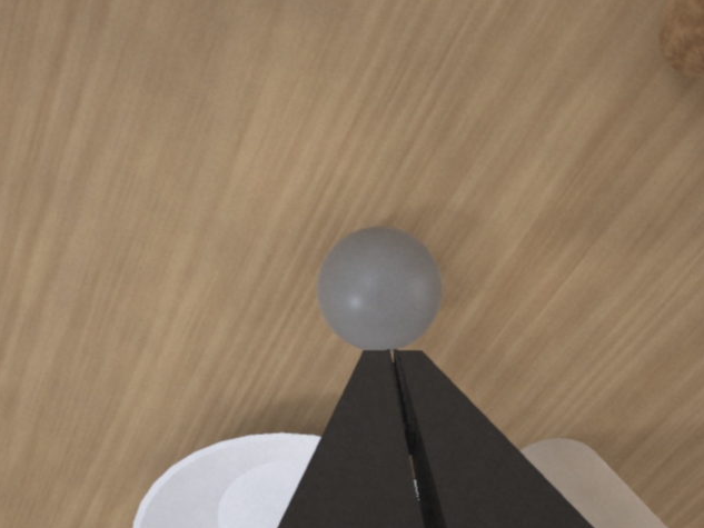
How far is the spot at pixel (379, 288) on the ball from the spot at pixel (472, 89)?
approximately 78 mm
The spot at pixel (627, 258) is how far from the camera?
approximately 154 mm
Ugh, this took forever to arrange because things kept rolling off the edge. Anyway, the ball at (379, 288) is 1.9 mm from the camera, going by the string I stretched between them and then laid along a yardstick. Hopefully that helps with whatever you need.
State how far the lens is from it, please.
That 1.9 mm doesn't fit this picture. I'd estimate 116 mm.
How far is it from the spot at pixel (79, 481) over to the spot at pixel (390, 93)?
approximately 228 mm
